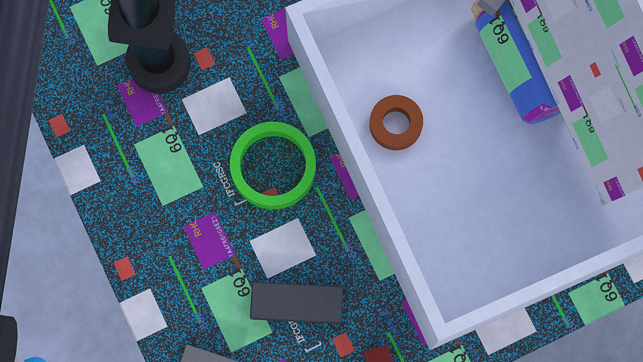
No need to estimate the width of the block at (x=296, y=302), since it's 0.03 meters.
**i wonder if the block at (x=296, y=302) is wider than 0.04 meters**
No.

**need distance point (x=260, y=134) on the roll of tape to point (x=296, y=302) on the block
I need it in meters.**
0.14 meters.

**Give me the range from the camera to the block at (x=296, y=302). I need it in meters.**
1.09 meters.

